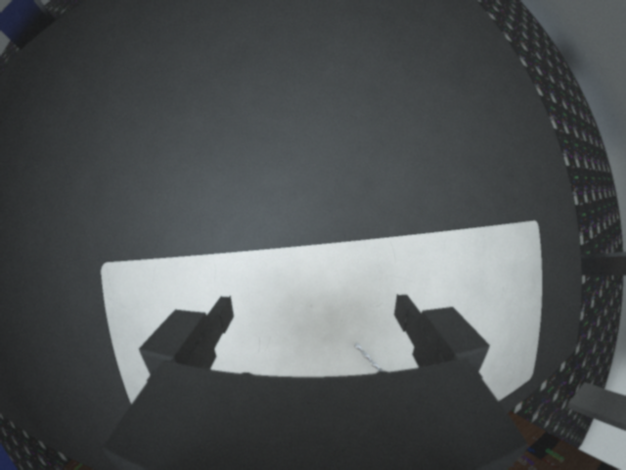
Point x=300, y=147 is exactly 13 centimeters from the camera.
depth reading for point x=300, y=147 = 13 centimeters
